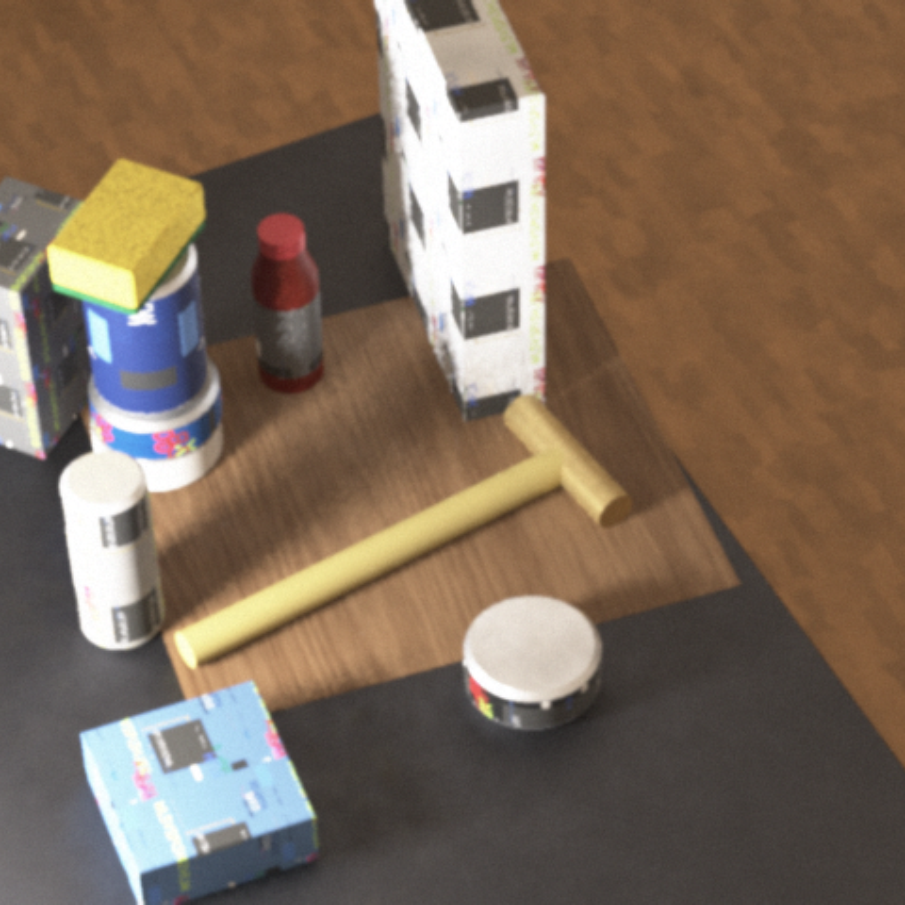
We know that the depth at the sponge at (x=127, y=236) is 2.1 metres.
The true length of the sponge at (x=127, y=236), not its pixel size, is 0.1 metres.
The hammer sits 2.2 metres from the camera.
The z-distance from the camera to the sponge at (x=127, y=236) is 2.1 metres.
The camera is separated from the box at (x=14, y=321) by 2.2 metres.
